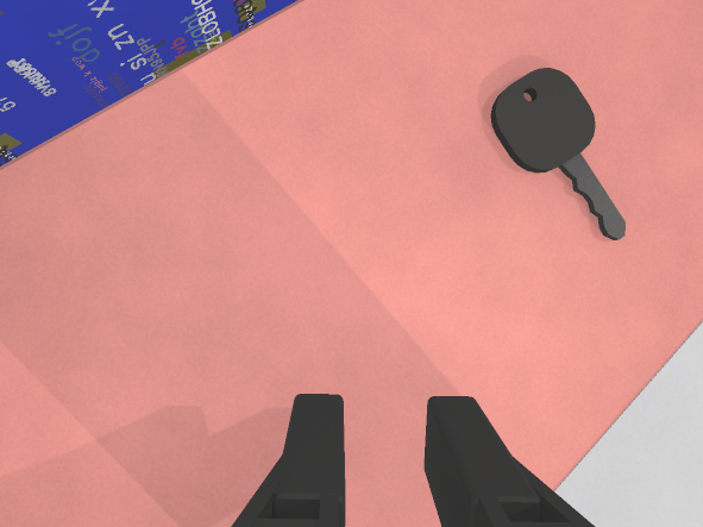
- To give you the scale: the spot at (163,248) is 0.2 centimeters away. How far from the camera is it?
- I think there's been a mix-up: it looks like 12.4 centimeters, not 0.2 centimeters.
